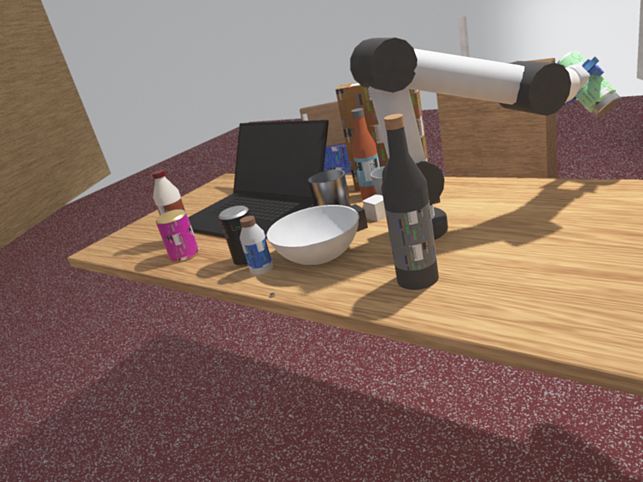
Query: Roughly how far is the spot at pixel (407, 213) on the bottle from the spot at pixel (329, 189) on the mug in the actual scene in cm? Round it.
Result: roughly 39 centimetres
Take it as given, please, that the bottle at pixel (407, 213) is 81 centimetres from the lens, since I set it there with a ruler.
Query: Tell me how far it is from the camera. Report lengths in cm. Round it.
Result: 81 centimetres
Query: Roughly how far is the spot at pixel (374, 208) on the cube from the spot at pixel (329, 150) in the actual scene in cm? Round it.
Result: roughly 281 centimetres
